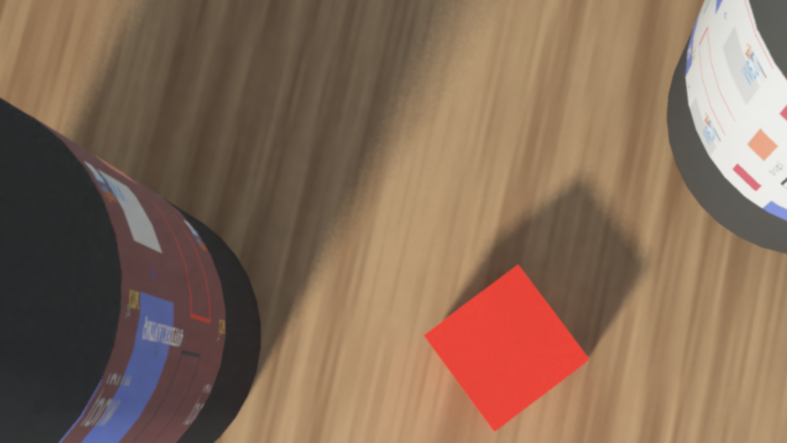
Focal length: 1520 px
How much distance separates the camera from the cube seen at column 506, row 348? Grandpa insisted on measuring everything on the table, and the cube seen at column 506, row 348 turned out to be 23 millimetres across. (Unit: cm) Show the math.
Physical size = 2.3 cm (given)
Edge pixels: (459, 383), (553, 312)
Apparent size = sqrt((553 - 459)^2 + (383 - 312)^2) = 118 px
Depth = focal length * physical size / apparent size = 1520 * 2.3 / 118 = 29.6 cm
